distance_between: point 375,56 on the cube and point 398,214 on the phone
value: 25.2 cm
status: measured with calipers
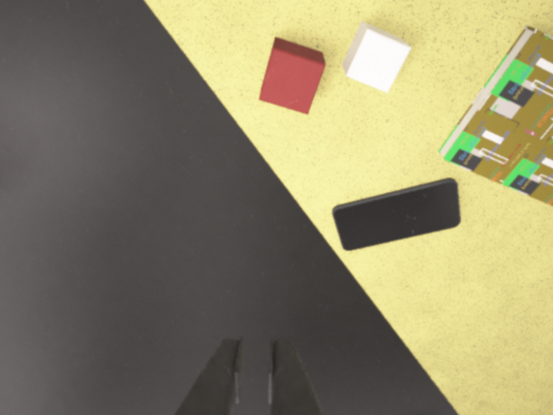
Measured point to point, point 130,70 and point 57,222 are 90.5 cm apart.
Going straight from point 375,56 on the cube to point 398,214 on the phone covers 25.2 cm.
